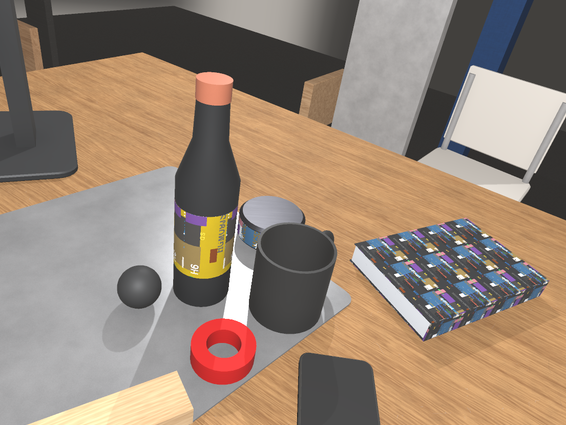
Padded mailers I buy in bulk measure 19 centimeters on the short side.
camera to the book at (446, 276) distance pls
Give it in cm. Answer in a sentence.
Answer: The scene depth at the book at (446, 276) is 52.9 centimeters.
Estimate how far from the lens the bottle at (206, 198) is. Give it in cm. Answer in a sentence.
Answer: The camera sees the bottle at (206, 198) at a depth of 39 centimeters.
